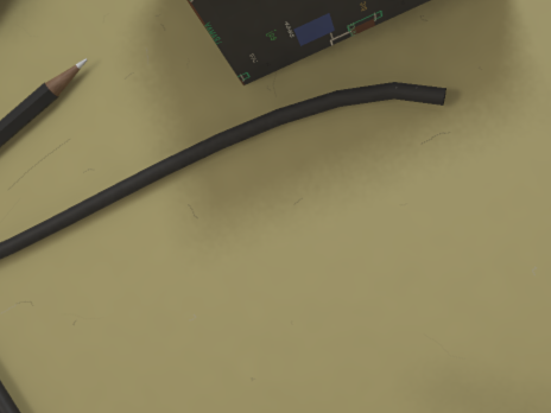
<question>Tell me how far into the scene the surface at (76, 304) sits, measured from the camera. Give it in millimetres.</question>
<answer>~253 mm</answer>
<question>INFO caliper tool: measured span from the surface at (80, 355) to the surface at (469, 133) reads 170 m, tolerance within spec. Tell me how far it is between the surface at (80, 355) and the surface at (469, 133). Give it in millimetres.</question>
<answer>About 167 mm, going by the photo. Is 170 m a typo?</answer>
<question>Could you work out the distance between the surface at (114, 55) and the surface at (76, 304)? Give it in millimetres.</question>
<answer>~107 mm</answer>
